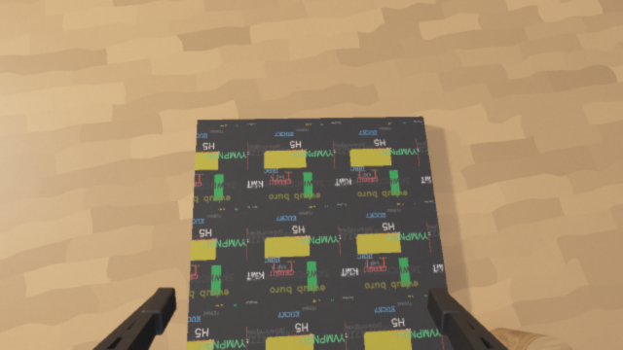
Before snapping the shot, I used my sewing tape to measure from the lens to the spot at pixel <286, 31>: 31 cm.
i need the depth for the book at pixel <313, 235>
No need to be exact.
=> 25 cm.
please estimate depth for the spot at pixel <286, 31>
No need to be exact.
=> 31 cm.
